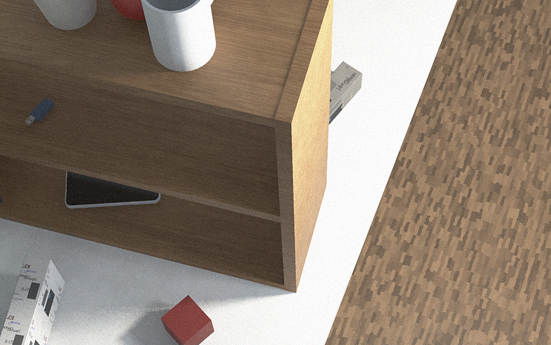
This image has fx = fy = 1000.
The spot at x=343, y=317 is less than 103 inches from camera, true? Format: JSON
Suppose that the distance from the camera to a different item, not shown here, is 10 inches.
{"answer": true}
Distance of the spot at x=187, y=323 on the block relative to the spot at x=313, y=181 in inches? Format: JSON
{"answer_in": 10.4}
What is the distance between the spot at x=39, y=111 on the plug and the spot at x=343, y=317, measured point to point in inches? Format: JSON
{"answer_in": 45.4}
